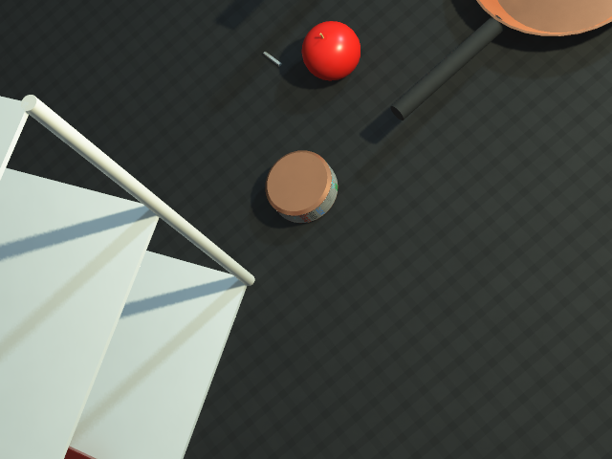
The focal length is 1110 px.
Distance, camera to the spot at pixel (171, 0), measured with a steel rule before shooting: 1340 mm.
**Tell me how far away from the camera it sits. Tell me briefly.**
That's 1340 mm.

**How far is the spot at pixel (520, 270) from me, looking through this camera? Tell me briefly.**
That's 1093 mm.

